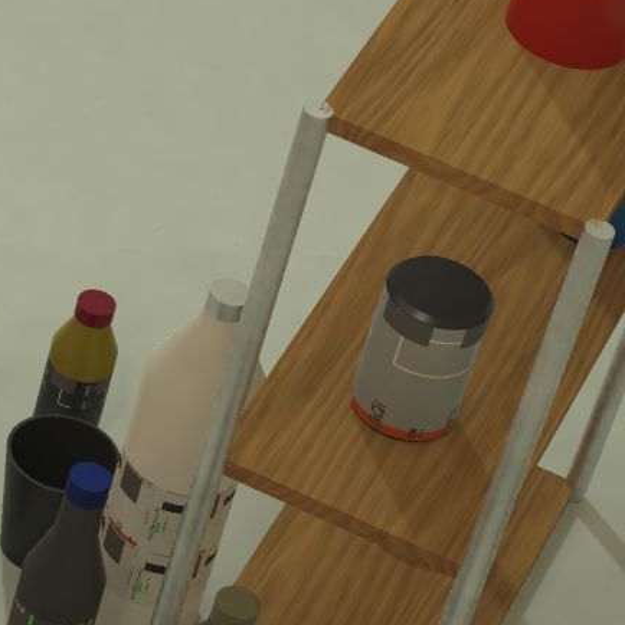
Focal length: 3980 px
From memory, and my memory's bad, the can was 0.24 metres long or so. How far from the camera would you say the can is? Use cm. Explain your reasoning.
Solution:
True size: about 12.6 cm
Endpoints: (392, 436), (451, 260)
Apparent size = sqrt((451 - 392)^2 + (436 - 260)^2) = 186 px
Depth = focal length * true size / apparent size = 3980 * 12.6 / 186 = 269.6 cm
